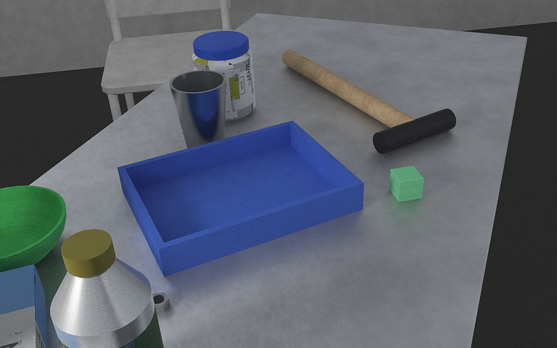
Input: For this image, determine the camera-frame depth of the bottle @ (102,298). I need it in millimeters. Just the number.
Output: 363
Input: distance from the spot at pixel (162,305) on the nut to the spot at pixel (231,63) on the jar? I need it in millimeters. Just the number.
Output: 359
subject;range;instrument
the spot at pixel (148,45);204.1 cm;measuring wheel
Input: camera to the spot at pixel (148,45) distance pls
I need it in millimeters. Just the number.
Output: 2041
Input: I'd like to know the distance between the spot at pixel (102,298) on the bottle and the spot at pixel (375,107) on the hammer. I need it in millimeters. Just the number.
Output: 504
